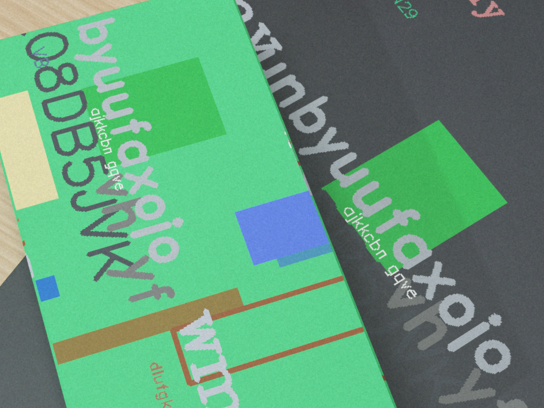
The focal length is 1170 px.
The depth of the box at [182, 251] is 0.35 m.
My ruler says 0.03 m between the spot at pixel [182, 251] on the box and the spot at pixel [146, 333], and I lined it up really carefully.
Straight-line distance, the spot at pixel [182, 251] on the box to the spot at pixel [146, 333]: 0.03 m.
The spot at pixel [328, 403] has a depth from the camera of 0.36 m.
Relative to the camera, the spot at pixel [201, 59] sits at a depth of 0.41 m.
